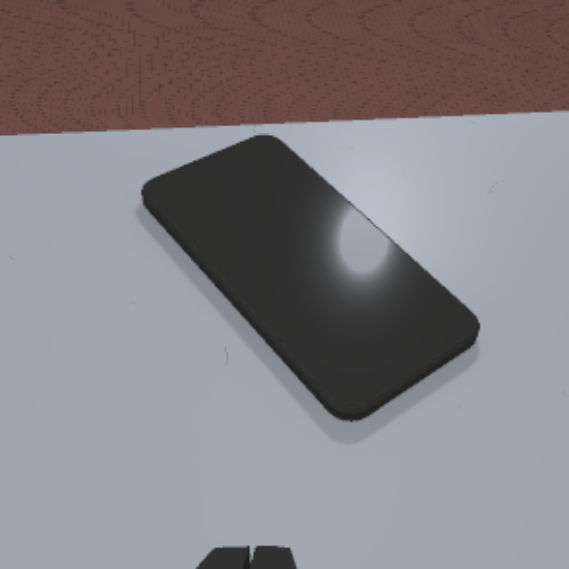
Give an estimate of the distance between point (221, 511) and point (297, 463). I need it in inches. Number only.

1.1

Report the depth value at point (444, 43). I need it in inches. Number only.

75.4

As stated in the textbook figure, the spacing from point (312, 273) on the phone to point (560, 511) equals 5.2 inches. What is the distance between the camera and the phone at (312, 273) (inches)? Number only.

12.6

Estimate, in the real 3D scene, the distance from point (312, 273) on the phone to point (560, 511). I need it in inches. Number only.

5.2

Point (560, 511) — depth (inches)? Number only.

10.2

